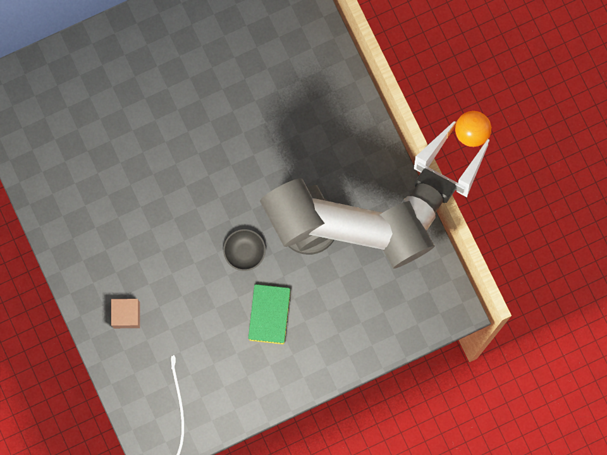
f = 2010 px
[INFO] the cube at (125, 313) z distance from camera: 13.2 ft
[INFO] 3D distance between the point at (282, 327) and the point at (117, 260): 1.2 ft
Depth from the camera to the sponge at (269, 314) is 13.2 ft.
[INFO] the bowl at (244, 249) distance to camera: 13.4 ft
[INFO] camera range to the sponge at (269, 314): 13.2 ft
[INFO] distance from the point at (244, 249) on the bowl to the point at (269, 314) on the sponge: 0.5 ft
